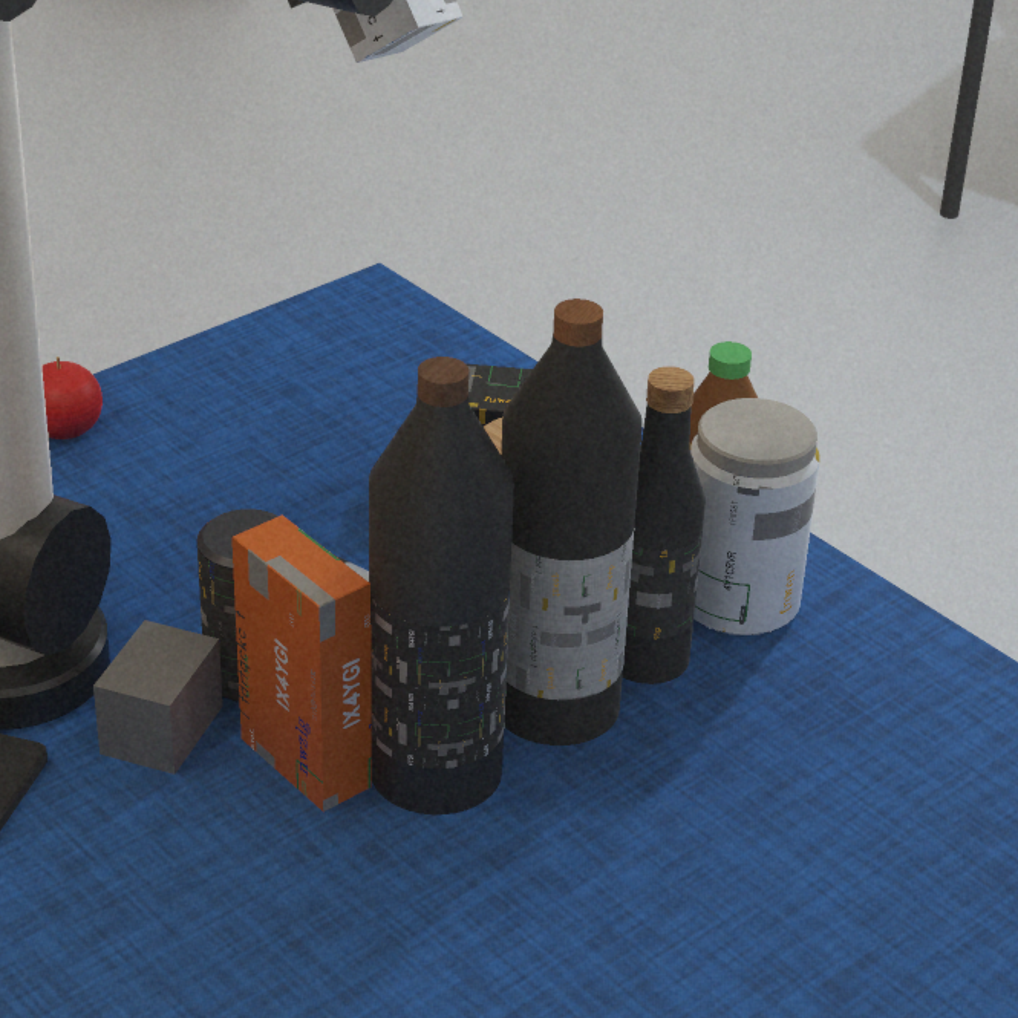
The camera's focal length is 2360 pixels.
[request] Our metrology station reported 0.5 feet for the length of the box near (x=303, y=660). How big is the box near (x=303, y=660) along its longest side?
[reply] 0.5 feet.
